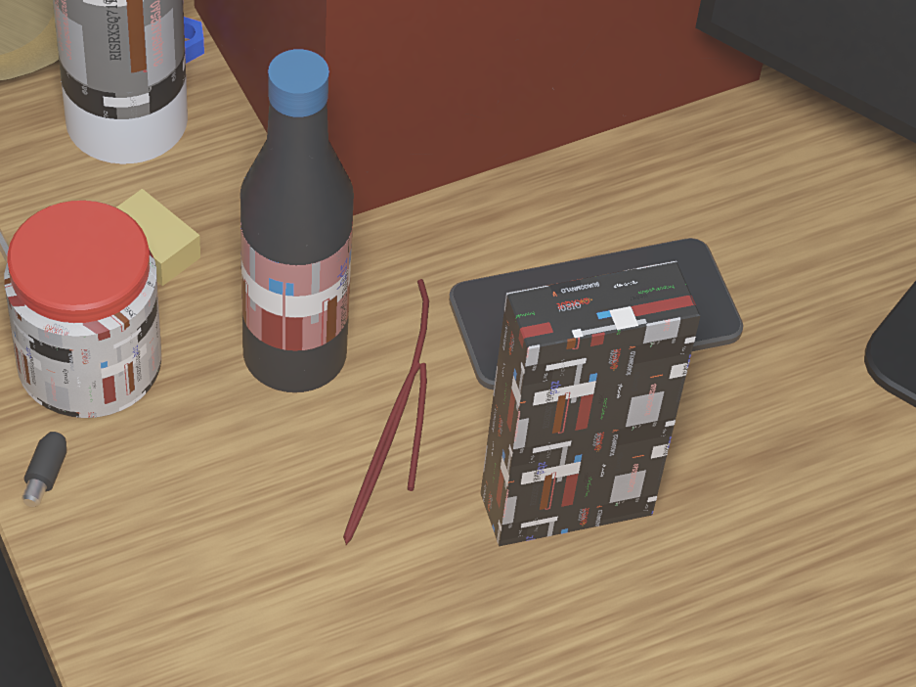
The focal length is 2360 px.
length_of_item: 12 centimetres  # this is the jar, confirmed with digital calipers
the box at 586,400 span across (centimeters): 9
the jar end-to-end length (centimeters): 12
